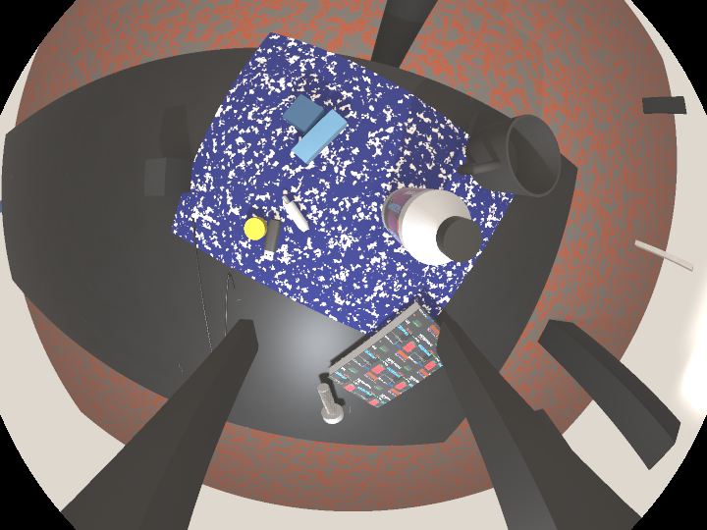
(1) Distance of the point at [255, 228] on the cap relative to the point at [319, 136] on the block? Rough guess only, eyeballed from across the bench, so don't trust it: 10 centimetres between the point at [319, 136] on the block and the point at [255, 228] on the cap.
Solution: 13 centimetres
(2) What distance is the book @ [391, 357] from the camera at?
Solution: 32 centimetres
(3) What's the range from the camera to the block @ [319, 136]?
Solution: 22 centimetres
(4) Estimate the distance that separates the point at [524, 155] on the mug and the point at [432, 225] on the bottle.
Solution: 22 centimetres
